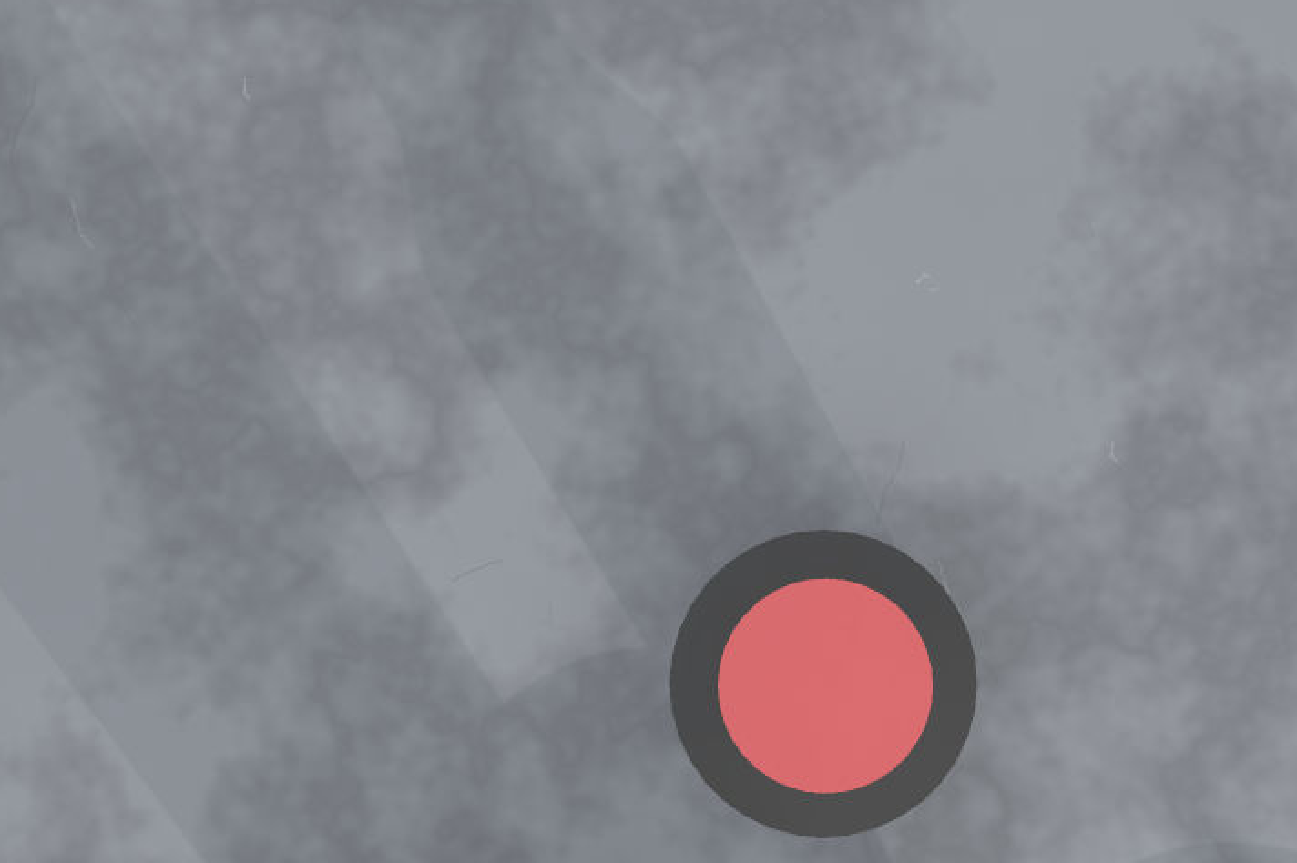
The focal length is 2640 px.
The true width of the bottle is 4.5 cm.
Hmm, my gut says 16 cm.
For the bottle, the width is 4.5 cm.
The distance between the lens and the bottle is 36.8 cm.
